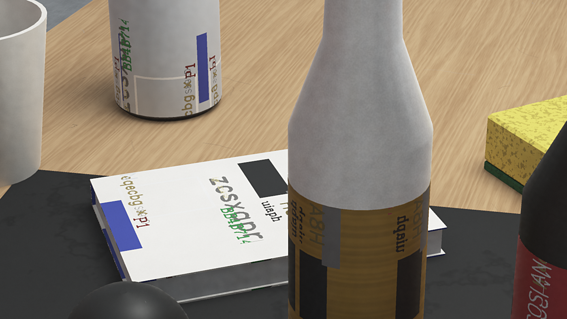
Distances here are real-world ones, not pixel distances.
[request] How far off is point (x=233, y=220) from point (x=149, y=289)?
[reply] About 14.1 centimeters.
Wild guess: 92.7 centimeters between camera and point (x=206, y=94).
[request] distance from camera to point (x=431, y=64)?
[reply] It's about 93.2 centimeters away.
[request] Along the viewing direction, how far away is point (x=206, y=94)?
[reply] I'd estimate 84.6 centimeters.
